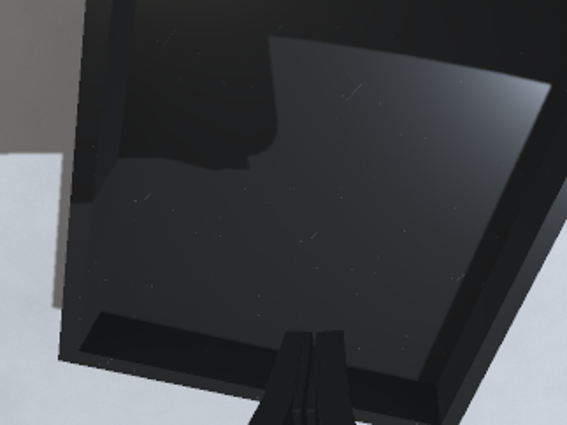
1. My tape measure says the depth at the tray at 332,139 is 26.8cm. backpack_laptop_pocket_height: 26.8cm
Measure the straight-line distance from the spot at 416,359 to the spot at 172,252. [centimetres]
12.9
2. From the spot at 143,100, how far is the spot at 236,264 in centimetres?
8.3
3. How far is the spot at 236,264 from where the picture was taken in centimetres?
30.6
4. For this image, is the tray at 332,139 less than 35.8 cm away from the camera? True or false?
true
